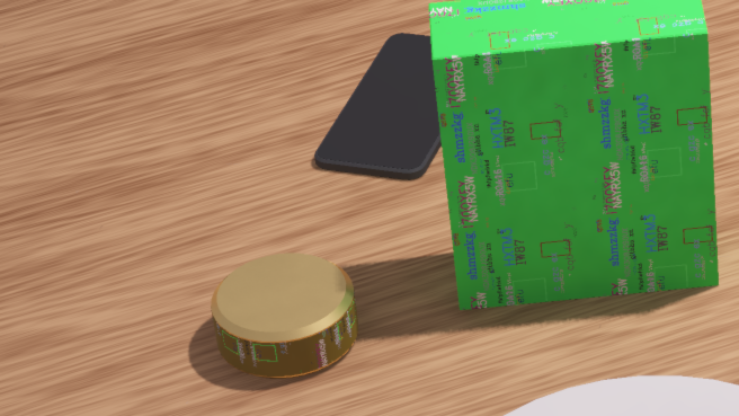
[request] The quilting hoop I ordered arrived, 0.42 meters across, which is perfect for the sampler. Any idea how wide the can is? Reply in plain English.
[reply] Around 0.08 meters, I'd say.
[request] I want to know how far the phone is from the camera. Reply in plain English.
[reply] I'd estimate 2.02 meters.
